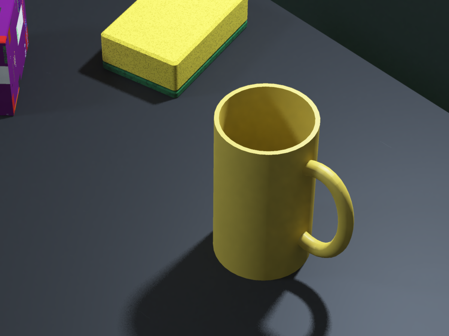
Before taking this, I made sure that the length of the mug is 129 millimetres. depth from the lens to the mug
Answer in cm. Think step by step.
True span = 12.9 cm (as stated)
Edges: (283, 277), (284, 86)
Span in pixels = sqrt((284 - 283)^2 + (277 - 86)^2) = 191 px
Focal length: about 1500 px
Distance = focal length * true span / span in pixels = 1500 * 12.9 / 191 = 101.3 cm
